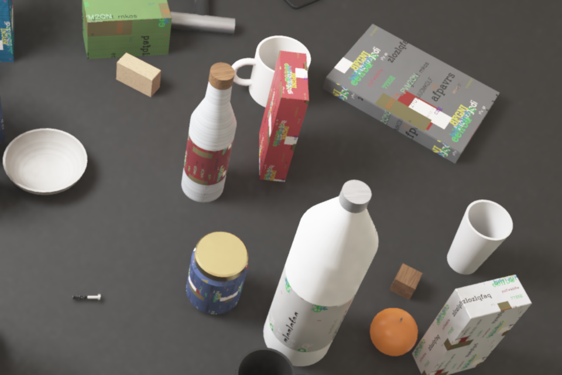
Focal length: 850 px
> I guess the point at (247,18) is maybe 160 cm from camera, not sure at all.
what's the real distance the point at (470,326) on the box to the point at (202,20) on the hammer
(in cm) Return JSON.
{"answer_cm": 68.4}
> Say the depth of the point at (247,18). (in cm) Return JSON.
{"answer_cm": 144.1}
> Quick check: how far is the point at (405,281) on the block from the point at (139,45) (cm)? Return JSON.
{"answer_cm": 55.2}
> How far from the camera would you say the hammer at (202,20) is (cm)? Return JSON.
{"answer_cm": 138.1}
